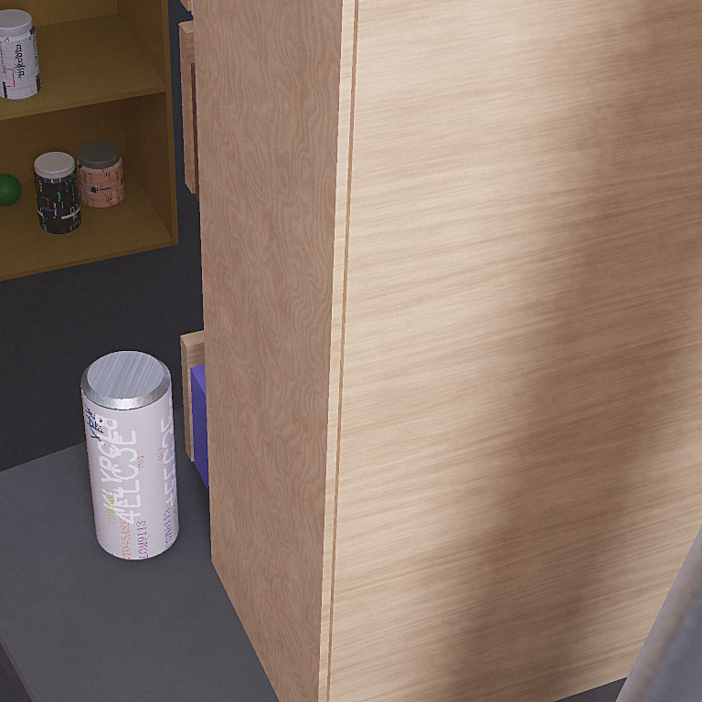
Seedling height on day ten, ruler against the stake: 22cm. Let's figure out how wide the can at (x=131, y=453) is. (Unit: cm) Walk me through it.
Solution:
Distance from the camera ≈ 88.5 cm
Opposite edges: (88, 459), (174, 452)
Size in the image = √((174 − 88)² + (459 − 452)²) = 86 px
Focal length ≈ 1470 px
Actual size = distance from the camera × size in the image / focal length = 88.5 × 86 / 1470 = 5.2 cm
